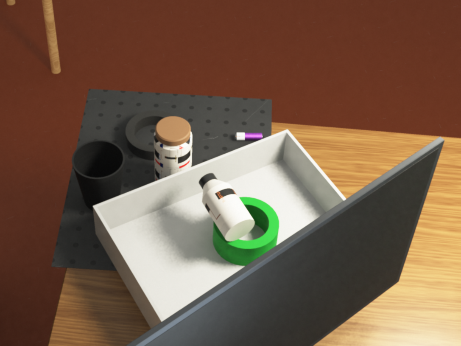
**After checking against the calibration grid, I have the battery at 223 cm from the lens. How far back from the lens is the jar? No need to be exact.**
199 cm

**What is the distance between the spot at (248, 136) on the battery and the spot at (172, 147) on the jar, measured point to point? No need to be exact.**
30 cm

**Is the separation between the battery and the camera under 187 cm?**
no

